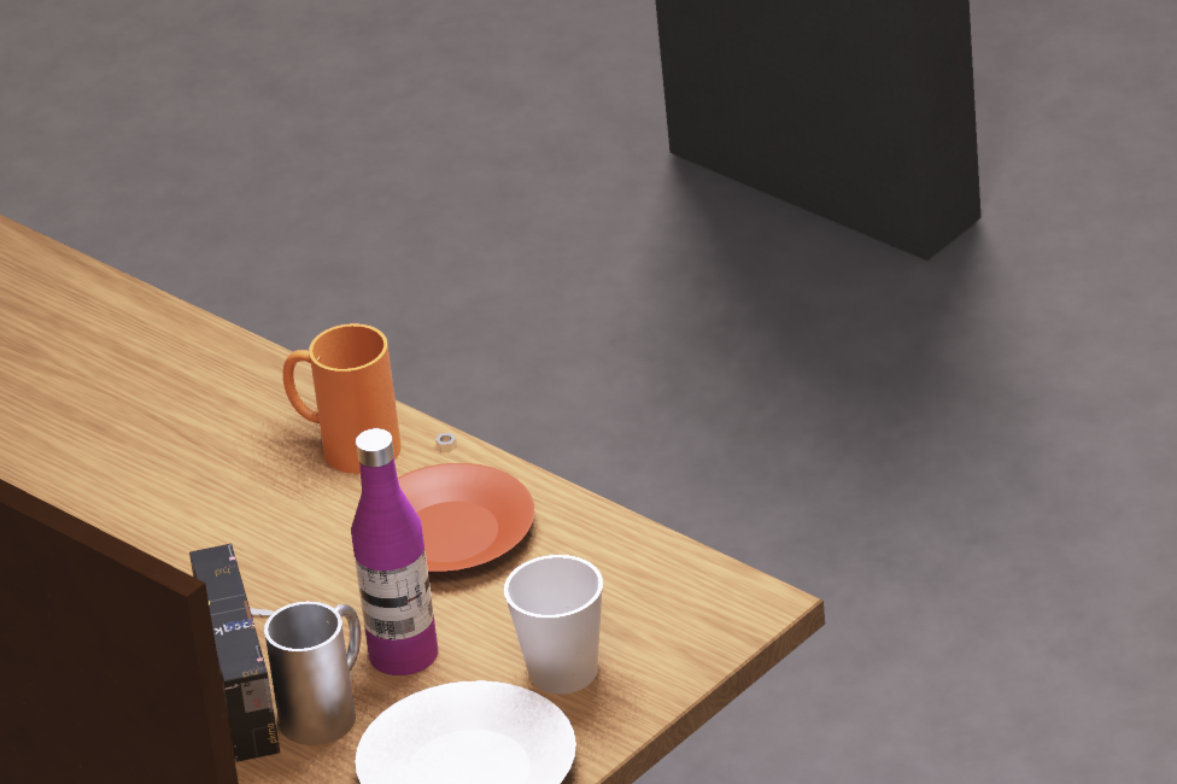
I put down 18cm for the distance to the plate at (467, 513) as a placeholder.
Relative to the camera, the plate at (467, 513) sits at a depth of 501cm.
